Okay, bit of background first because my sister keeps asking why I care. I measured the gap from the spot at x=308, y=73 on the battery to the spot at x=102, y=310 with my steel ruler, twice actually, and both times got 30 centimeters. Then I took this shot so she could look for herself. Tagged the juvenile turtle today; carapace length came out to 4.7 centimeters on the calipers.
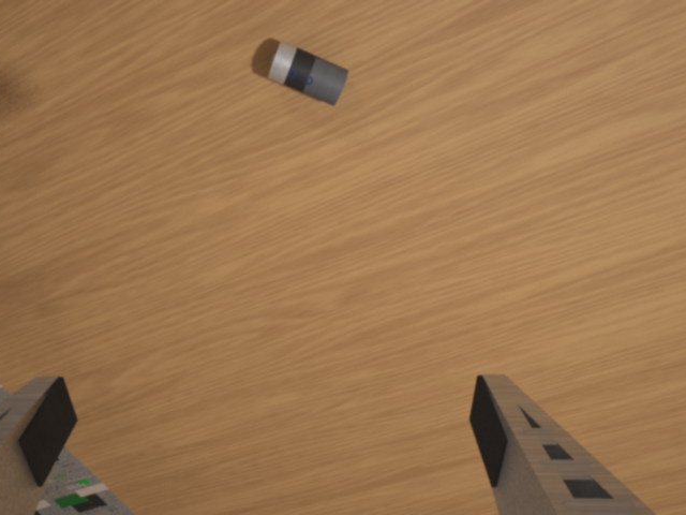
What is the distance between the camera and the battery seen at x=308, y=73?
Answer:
34.5 centimeters.
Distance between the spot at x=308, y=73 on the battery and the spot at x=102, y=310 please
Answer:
30 centimeters.
